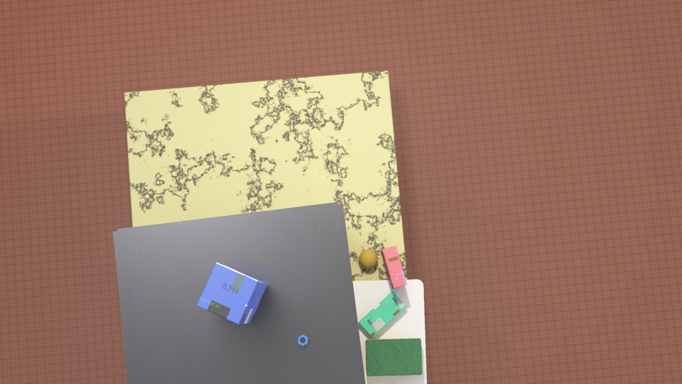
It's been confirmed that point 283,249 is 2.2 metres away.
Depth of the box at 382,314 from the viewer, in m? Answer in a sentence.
The camera is 2.67 metres from the box at 382,314.
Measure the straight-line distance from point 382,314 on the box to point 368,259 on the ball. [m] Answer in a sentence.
It comes to 0.15 metres.
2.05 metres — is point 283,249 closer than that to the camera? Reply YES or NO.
NO.
